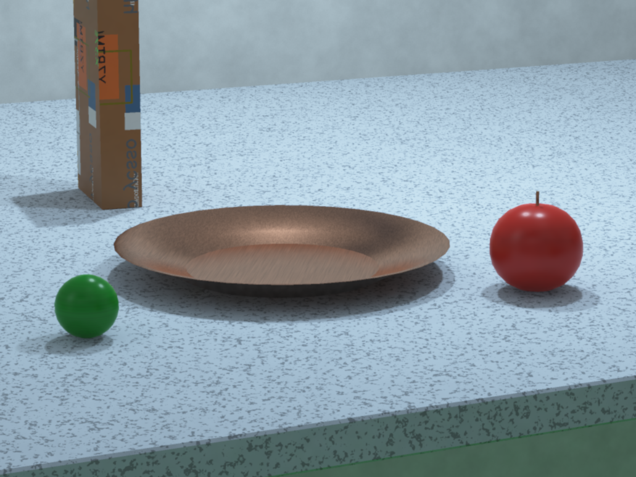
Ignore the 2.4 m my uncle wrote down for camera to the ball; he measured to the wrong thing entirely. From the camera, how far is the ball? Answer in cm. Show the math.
Real span ≈ 4.2 cm
Endpoints: (64, 328), (109, 283)
Span in pixels = √((109 − 64)² + (328 − 283)²) = 64 px
Focal length ≈ 2160 px
Distance = focal length × real span / span in pixels = 2160 × 4.2 / 64 = 141.8 cm
